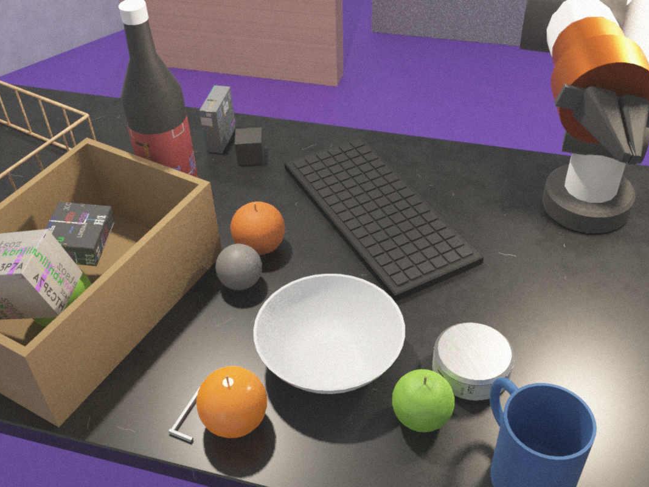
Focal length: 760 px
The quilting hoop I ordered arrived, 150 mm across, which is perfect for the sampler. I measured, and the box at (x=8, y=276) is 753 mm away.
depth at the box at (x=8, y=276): 753 mm
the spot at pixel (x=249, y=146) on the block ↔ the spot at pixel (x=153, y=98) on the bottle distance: 225 mm
